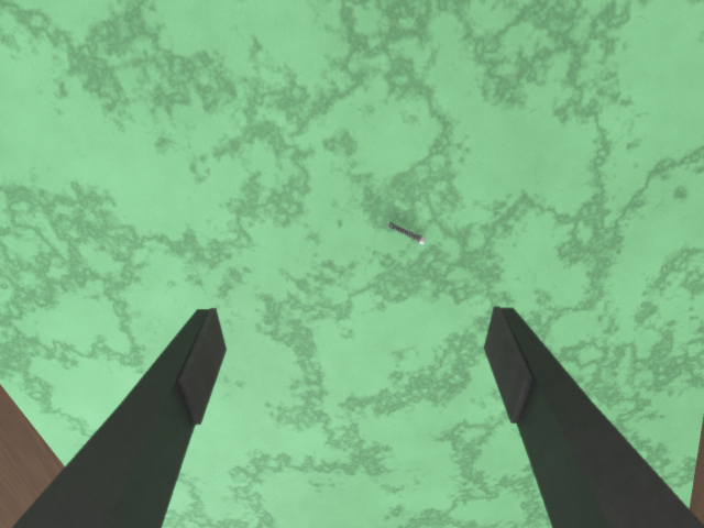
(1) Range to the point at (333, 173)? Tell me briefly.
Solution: Looks like 18.9 cm.
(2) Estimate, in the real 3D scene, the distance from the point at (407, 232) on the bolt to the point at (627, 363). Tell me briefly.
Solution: About 15.7 cm, straight-line.
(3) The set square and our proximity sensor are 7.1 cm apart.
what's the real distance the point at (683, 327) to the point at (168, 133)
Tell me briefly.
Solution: Around 28.5 cm, point to point.
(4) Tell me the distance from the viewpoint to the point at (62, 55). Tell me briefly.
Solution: Approximately 16.7 cm.
